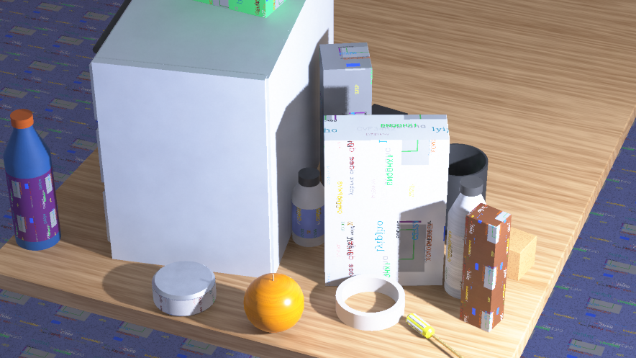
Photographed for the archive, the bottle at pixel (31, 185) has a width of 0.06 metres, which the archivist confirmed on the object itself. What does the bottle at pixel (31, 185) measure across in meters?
0.06 metres
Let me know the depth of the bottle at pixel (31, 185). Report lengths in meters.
about 2.07 metres
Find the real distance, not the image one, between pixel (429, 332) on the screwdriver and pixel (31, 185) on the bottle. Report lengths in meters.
about 0.55 metres
